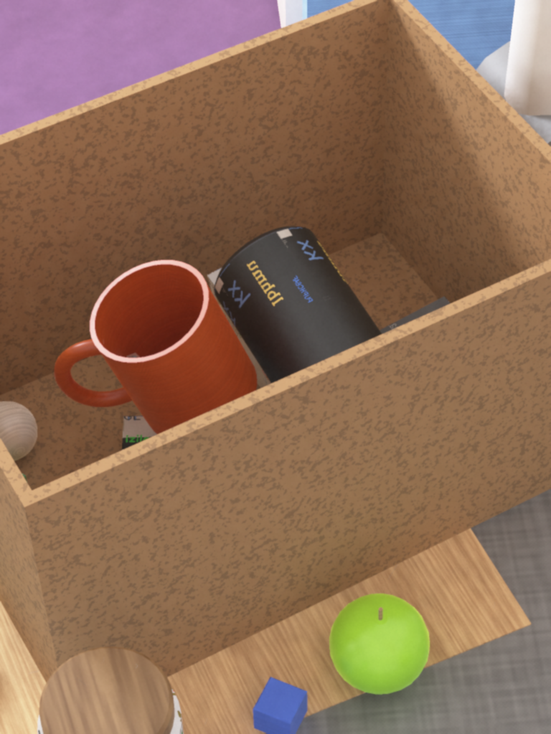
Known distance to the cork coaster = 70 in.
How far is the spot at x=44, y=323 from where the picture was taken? 49.3 in
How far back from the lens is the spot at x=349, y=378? 40.1 in
